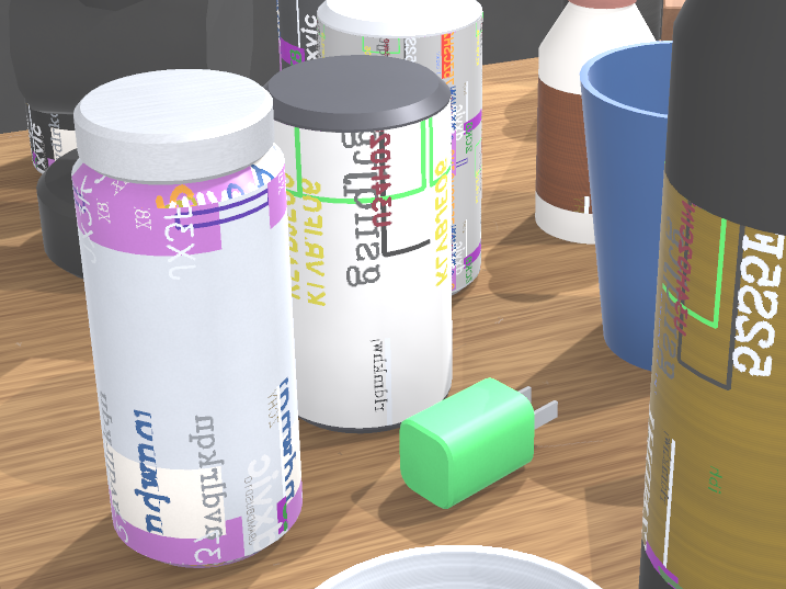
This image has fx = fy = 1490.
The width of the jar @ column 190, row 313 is 0.059 m.
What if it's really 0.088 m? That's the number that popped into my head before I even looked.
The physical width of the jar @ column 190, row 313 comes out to 0.059 m.
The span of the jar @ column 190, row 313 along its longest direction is 0.151 m.
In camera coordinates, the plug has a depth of 0.483 m.
